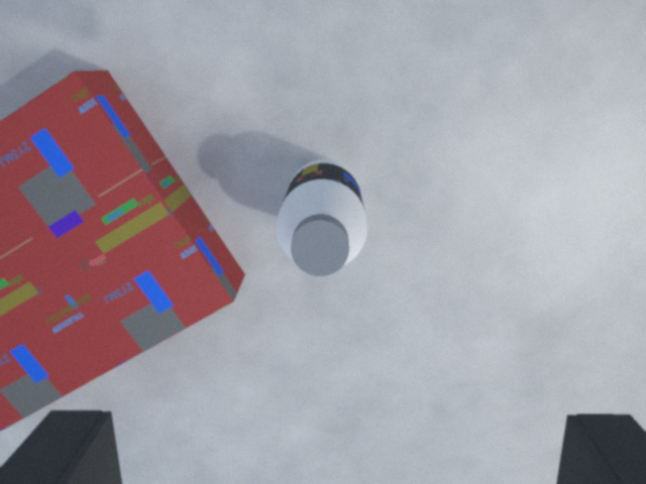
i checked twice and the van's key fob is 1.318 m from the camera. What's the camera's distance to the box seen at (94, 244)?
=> 0.361 m
